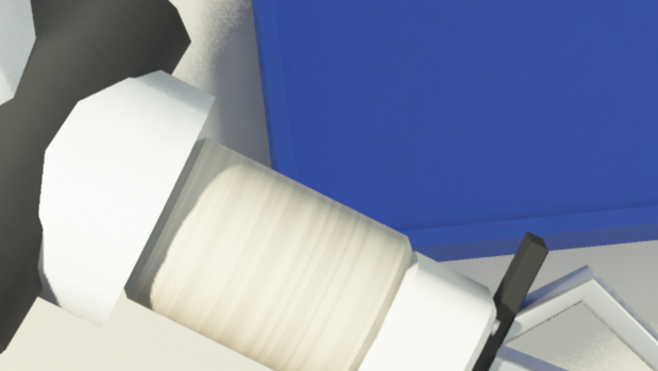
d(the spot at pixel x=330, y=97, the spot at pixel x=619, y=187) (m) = 0.13
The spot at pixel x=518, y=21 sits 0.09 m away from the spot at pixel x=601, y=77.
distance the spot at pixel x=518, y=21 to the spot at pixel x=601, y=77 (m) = 0.09
